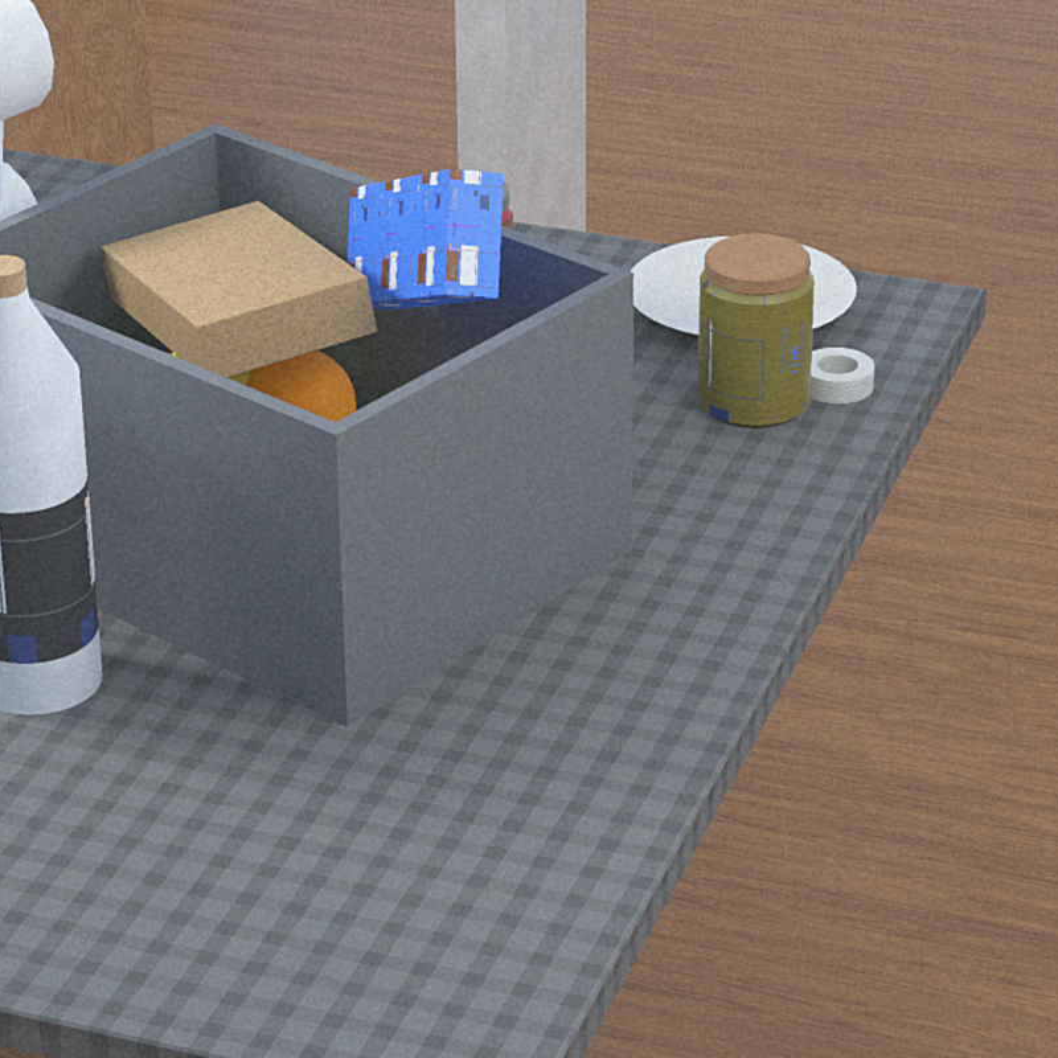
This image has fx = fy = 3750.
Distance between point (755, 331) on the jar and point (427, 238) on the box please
Approx. 0.35 meters.
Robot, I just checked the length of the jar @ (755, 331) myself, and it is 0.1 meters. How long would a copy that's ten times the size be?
1 meter.
